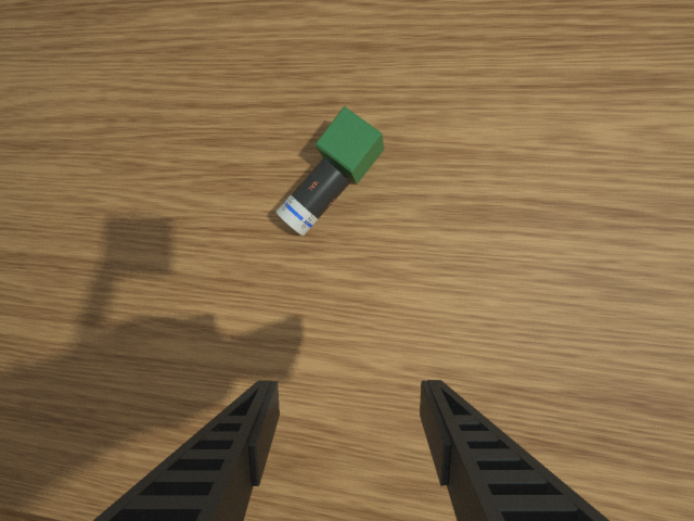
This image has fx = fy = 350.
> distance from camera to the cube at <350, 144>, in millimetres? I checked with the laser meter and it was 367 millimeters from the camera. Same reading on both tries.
367
